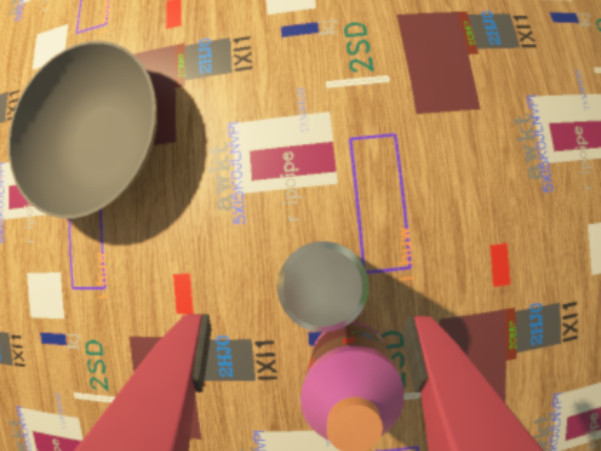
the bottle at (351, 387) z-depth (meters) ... 0.235
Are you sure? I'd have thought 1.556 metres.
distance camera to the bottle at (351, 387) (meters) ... 0.235
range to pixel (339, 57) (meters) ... 0.381
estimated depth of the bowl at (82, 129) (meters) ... 0.399
